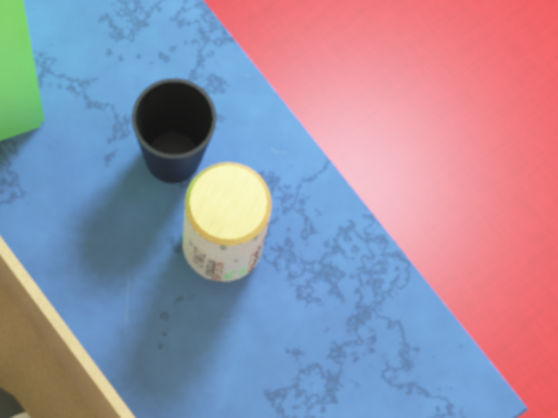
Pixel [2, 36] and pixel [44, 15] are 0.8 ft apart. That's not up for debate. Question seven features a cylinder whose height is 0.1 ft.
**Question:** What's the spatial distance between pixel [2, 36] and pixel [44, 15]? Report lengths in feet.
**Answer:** 0.8 ft

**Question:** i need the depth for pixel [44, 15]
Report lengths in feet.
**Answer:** approx. 5.1 ft

